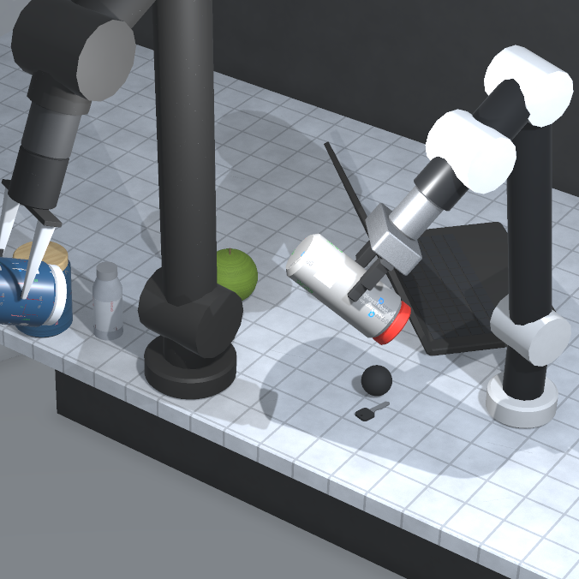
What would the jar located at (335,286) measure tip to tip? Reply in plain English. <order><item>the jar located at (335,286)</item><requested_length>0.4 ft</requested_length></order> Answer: Around 0.5 ft long.
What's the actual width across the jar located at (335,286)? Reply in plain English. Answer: I'd estimate 0.2 ft.
